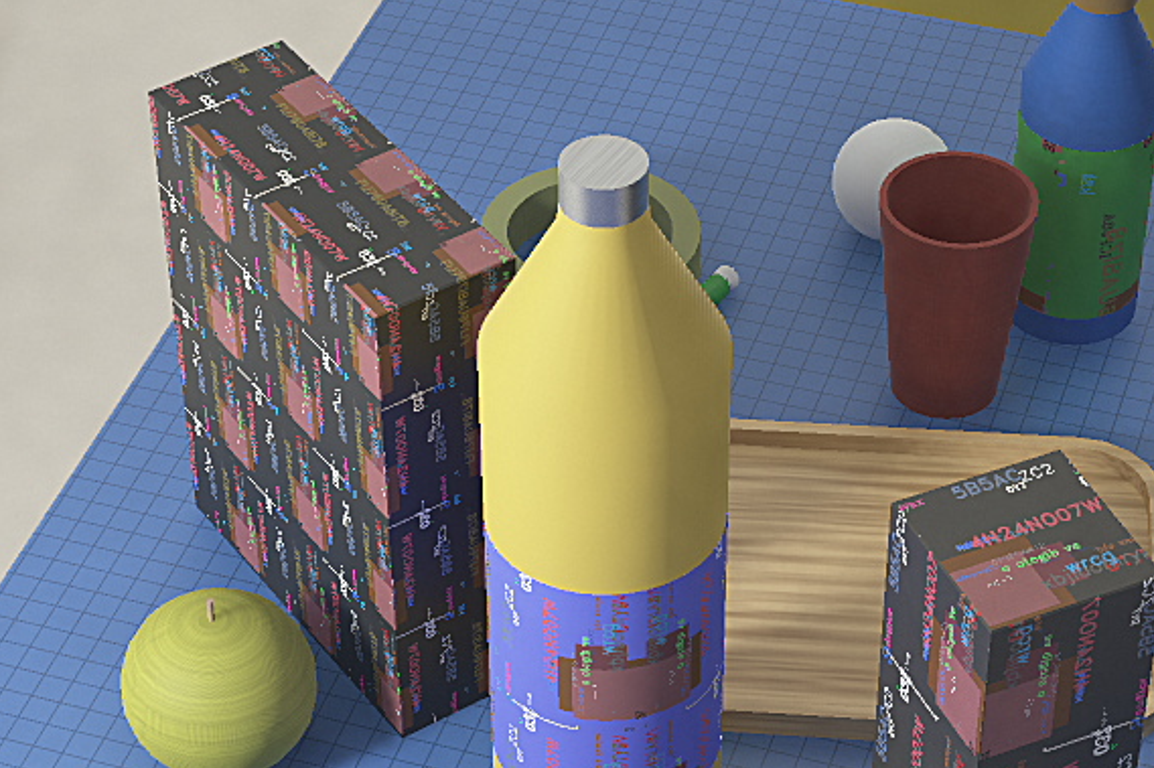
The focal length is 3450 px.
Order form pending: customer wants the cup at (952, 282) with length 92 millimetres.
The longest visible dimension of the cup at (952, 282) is 114 millimetres.
